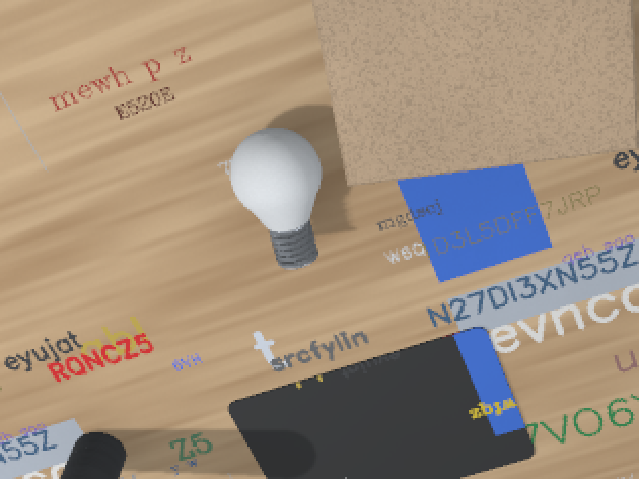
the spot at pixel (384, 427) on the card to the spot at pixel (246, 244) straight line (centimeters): 7.6
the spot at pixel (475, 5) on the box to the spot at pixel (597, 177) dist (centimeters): 7.1
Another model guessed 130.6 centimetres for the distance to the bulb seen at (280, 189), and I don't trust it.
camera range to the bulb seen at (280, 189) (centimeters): 27.7
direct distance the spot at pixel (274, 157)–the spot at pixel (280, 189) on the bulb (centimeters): 0.8
